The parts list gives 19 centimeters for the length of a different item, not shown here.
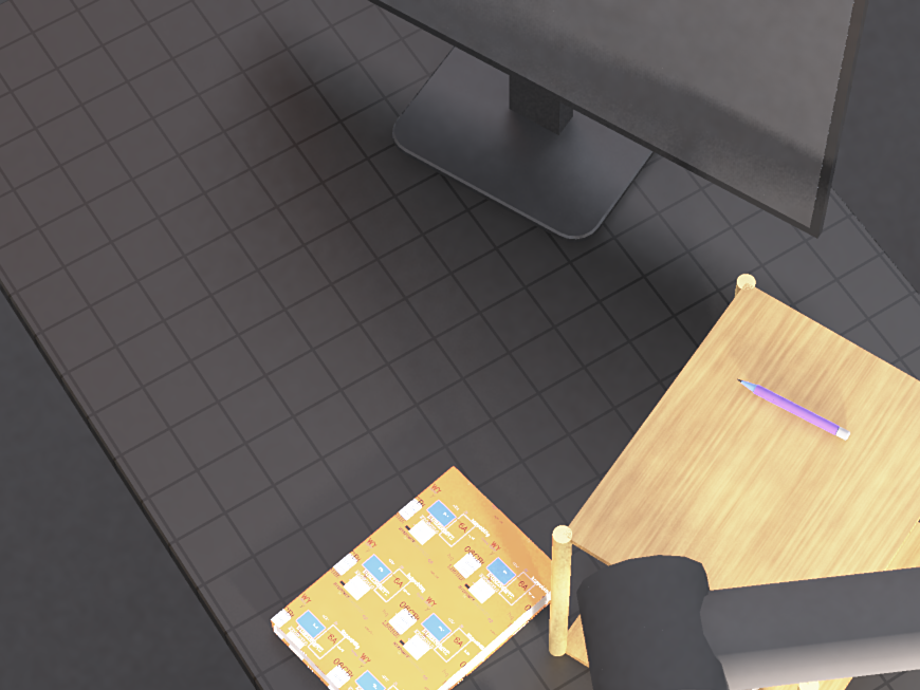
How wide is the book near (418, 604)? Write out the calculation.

Depth ≈ 226.4 cm
Opposite edges: (364, 541), (475, 667)
Span in the image = sqrt((475 - 364)^2 + (667 - 541)^2) = 168 px
Focal length ≈ 2690 px
Physical span = depth * span in the image / focal length = 226.4 * 168 / 2690 = 14.1 cm
